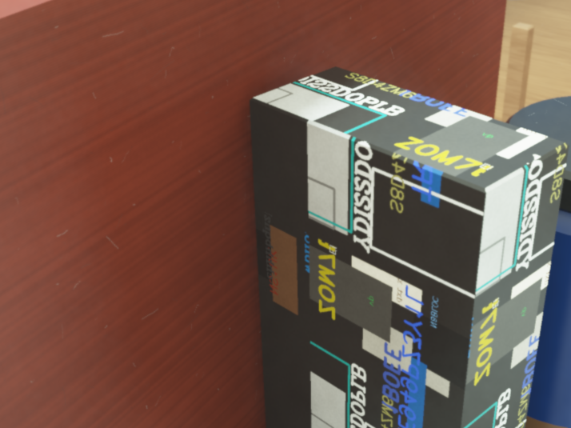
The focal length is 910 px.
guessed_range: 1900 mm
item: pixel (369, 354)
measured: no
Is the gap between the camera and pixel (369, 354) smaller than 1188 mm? yep
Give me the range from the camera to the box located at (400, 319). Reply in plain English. The z-distance from the camera to the box located at (400, 319) is 269 mm.
